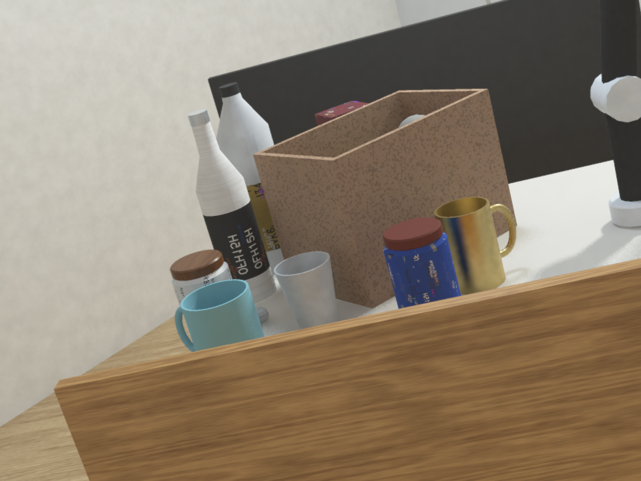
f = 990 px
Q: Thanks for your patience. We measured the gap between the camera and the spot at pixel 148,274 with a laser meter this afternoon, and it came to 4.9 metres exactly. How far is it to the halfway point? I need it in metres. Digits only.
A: 2.45
